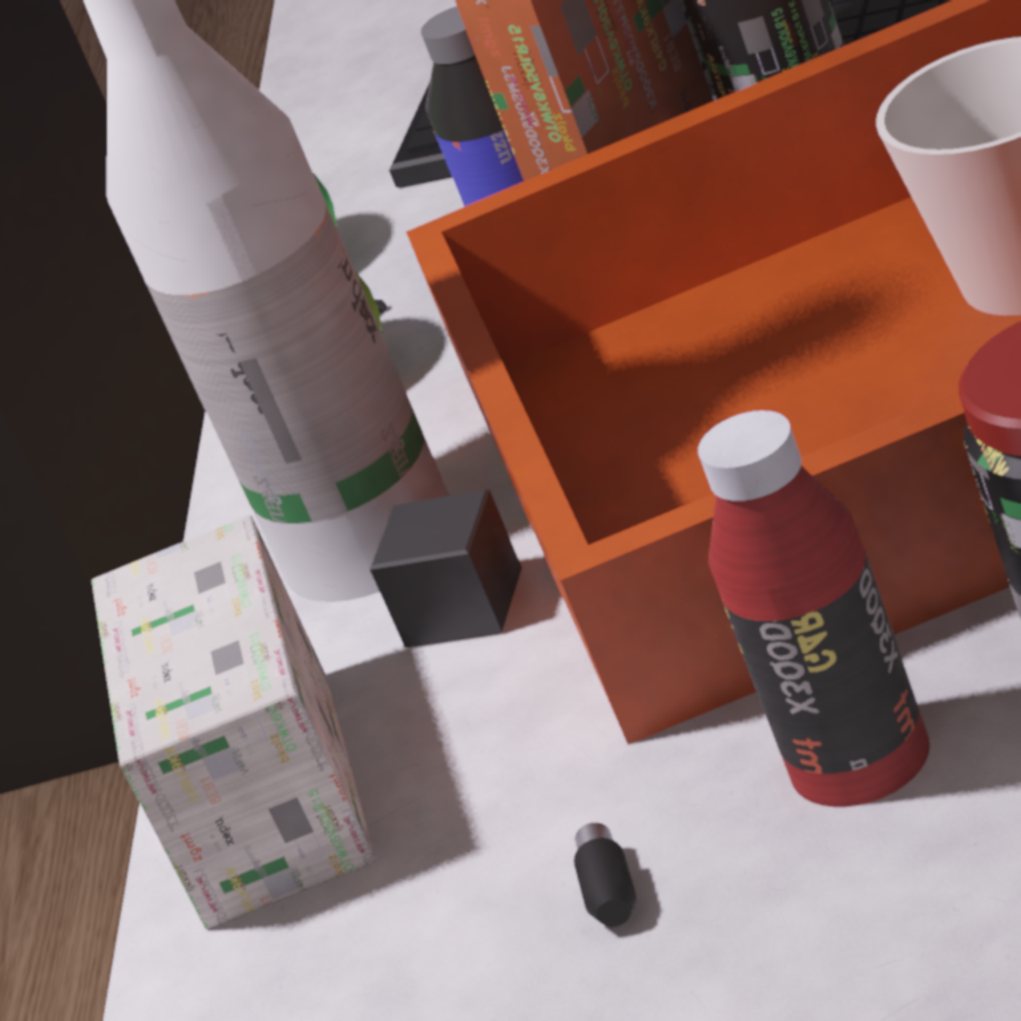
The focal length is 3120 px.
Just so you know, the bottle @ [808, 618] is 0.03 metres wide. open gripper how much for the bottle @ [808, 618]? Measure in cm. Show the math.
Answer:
Real size ≈ 3.0 cm (from the question)
Answer: 3.0 cm
